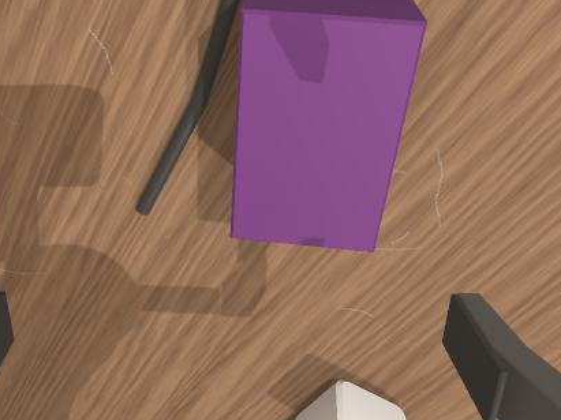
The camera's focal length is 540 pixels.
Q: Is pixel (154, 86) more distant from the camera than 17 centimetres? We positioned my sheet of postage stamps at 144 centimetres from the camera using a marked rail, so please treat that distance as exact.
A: yes
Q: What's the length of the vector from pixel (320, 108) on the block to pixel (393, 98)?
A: approximately 2 centimetres
